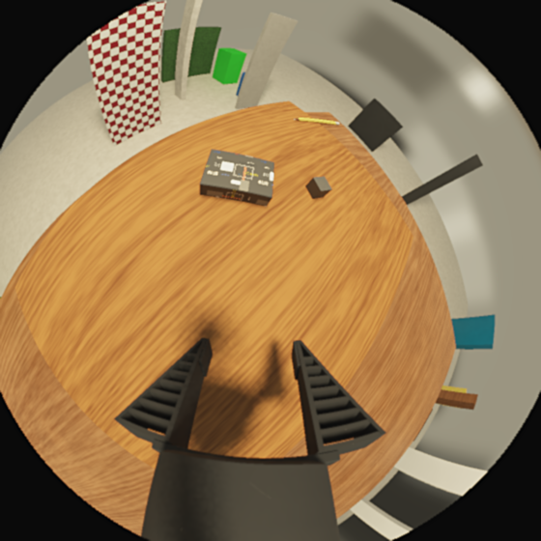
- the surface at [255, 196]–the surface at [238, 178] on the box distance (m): 0.027
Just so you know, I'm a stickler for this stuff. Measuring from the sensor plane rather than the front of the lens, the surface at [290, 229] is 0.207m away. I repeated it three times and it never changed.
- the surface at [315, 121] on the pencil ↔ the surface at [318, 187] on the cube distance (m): 0.211
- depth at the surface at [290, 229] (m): 0.207
